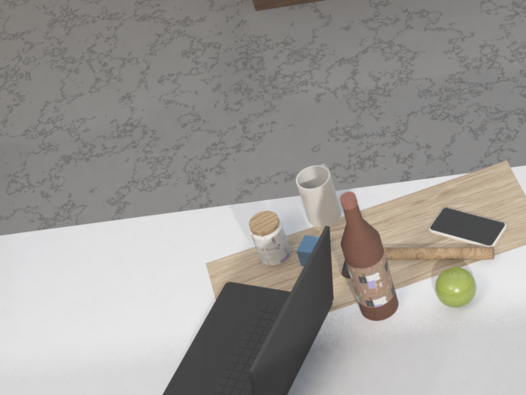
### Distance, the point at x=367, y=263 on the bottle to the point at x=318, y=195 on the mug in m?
About 0.31 metres

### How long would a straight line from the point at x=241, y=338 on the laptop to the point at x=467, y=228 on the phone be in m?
About 0.51 metres

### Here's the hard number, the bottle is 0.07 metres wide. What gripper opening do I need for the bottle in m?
0.07 metres

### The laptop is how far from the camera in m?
About 2.75 metres

